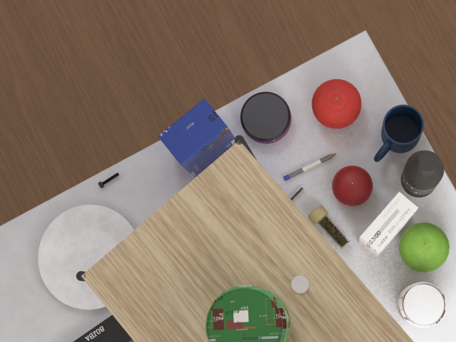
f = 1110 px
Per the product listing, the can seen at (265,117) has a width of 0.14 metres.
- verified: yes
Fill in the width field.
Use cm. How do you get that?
Physical size = 14.0 cm (your figure)
No estimate is needed, so the answer is 14.0 cm.
